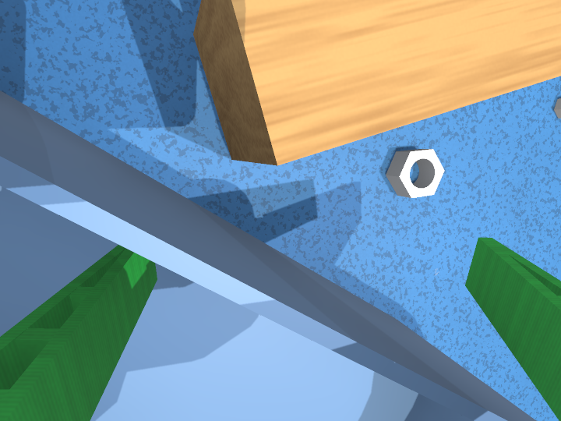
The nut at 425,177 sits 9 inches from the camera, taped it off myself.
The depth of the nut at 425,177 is 9 inches.
